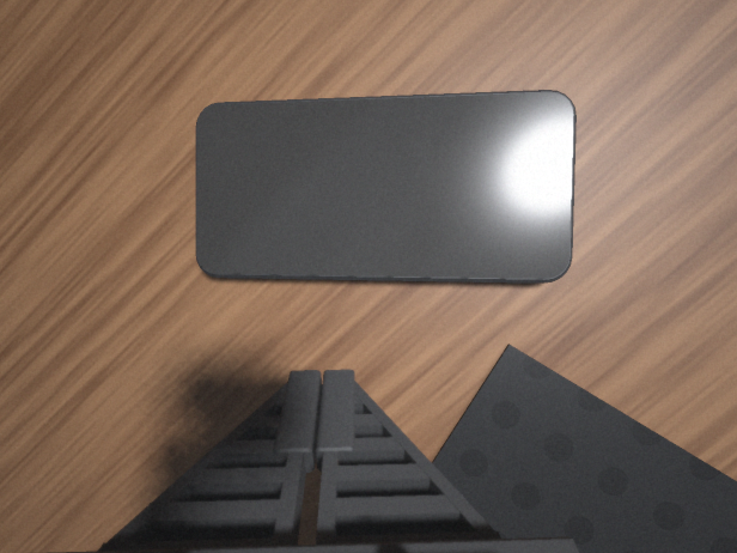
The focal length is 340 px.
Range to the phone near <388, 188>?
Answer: Measured from the camera, the phone near <388, 188> is 14.3 cm away.
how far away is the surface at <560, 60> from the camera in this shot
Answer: The z-distance from the camera to the surface at <560, 60> is 14.3 cm.
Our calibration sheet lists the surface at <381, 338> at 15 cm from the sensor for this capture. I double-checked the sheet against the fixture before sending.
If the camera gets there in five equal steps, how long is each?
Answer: That comes to 3 cm.
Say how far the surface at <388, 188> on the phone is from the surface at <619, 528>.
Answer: Taking depth into account, the surface at <388, 188> on the phone and the surface at <619, 528> are 16.9 cm apart.
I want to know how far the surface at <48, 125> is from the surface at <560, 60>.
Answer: Measured in 3D, the distance from the surface at <48, 125> to the surface at <560, 60> is 23.5 cm.
